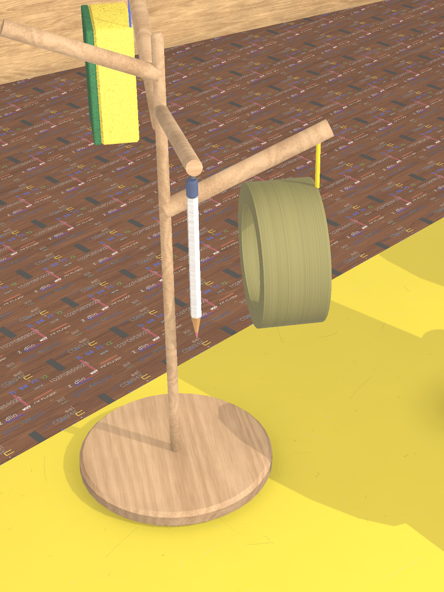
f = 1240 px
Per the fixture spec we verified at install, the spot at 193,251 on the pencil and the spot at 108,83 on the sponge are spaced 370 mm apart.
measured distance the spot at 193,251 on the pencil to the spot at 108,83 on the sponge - 370 mm
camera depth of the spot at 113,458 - 1129 mm
